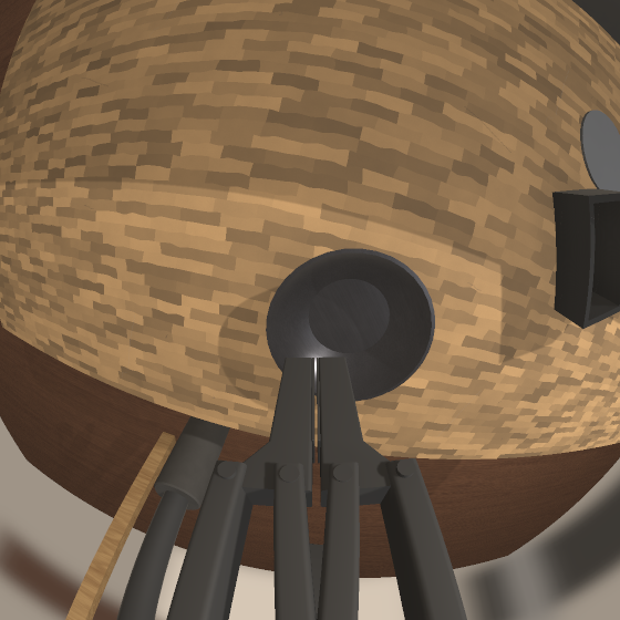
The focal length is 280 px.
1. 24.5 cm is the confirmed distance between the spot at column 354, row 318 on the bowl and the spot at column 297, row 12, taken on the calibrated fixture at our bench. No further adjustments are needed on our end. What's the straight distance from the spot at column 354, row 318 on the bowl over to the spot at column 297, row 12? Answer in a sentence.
Going straight from the spot at column 354, row 318 on the bowl to the spot at column 297, row 12 covers 24.5 cm.
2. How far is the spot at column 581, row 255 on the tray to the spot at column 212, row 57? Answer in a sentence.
Going straight from the spot at column 581, row 255 on the tray to the spot at column 212, row 57 covers 32.2 cm.
